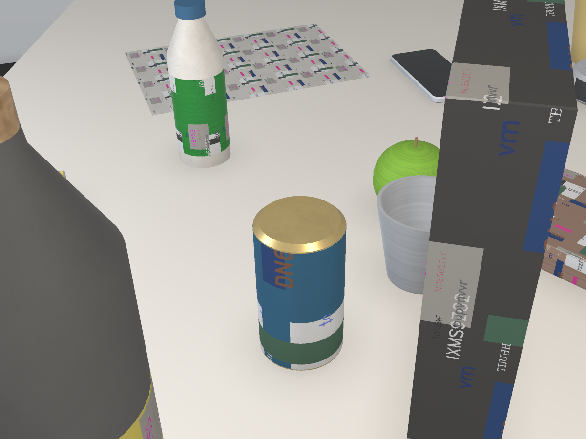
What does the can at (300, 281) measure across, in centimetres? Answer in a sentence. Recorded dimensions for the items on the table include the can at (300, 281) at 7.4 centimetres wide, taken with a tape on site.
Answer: Edge to edge, the can at (300, 281) spans 7.4 centimetres.
